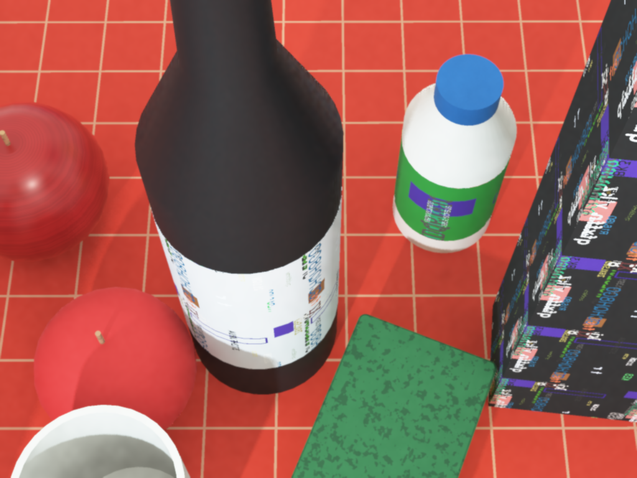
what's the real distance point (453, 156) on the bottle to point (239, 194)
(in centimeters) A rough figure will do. 16
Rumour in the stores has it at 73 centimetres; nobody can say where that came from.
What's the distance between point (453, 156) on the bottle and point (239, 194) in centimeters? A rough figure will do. 16
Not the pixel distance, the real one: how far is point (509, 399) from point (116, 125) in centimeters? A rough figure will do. 27
